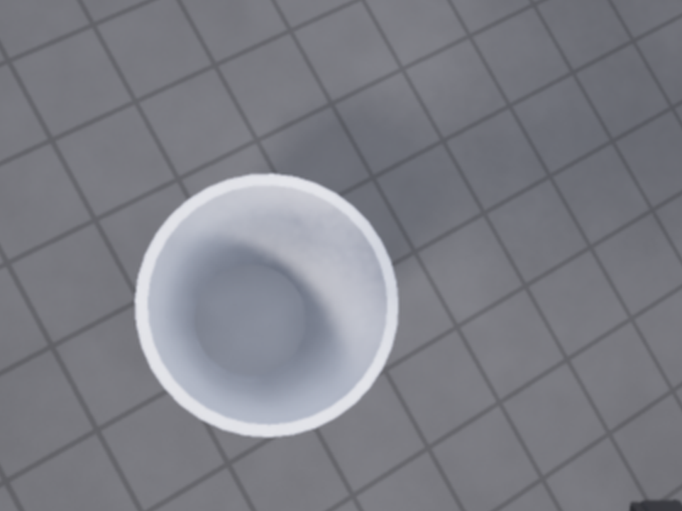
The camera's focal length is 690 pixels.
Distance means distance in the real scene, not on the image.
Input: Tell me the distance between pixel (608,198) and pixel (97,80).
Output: 23.2 cm.
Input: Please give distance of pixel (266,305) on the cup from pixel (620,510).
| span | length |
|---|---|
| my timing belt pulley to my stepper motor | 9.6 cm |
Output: 17.8 cm.
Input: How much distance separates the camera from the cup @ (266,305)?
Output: 28.1 cm.
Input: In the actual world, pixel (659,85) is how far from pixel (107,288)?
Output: 27.1 cm.
